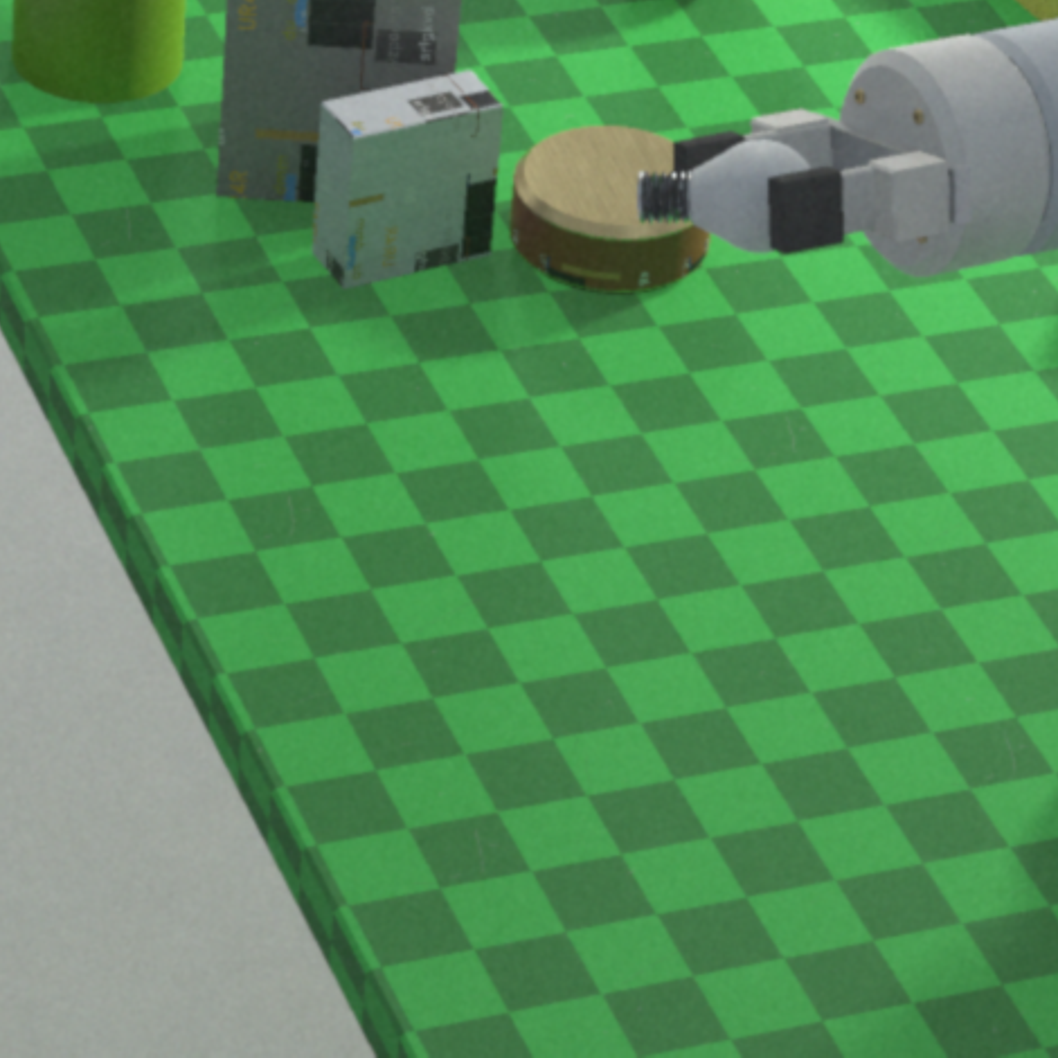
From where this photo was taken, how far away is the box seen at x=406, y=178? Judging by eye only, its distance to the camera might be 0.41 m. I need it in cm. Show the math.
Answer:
Actual size ≈ 7.8 cm
Edge pixels: (316, 199), (498, 160)
Size in pixels = sqrt((498 - 316)^2 + (199 - 160)^2) = 186 px
Focal length ≈ 5780 px
Depth = focal length * actual size / size in pixels = 5780 * 7.8 / 186 = 242.4 cm
